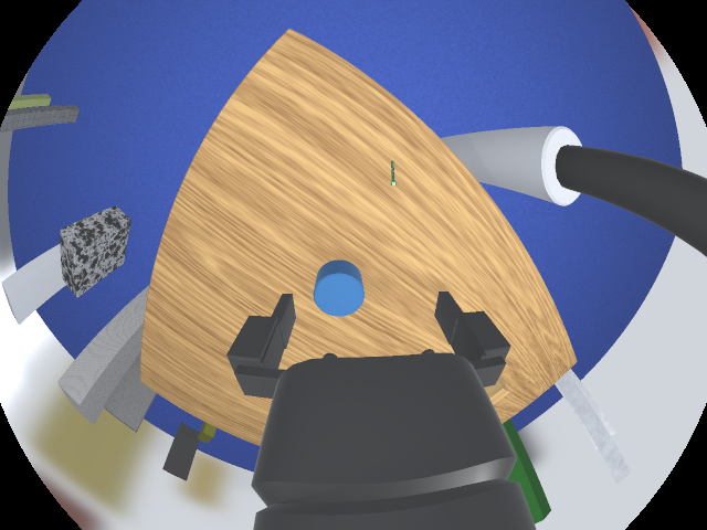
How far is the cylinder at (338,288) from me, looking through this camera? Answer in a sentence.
The cylinder at (338,288) sits 19.8 centimeters from the camera.
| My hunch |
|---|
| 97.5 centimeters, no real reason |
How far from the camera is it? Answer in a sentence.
The cylinder at (338,288) has a depth from the camera of 19.8 centimeters.
